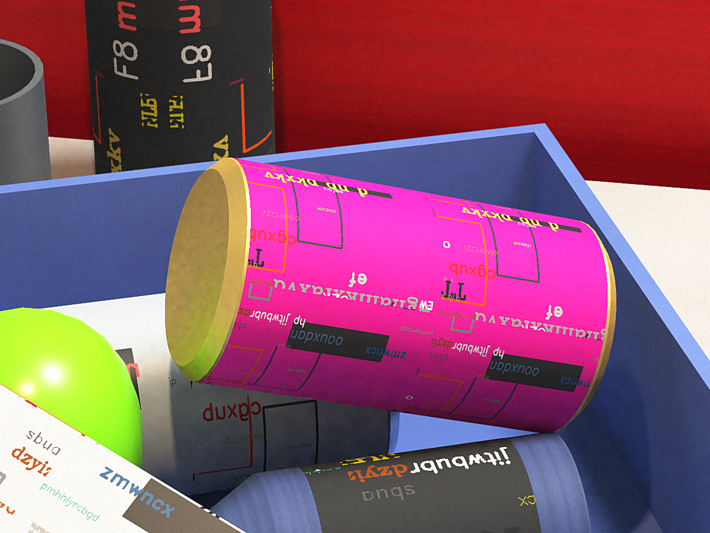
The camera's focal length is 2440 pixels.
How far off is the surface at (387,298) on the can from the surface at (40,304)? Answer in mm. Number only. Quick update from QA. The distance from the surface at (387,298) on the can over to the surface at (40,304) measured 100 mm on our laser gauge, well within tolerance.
100

